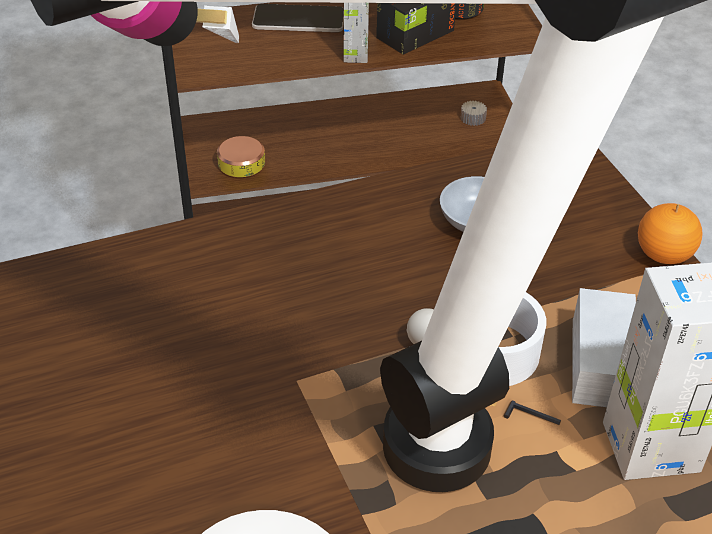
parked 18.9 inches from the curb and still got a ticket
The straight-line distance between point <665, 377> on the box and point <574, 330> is 8.5 inches.
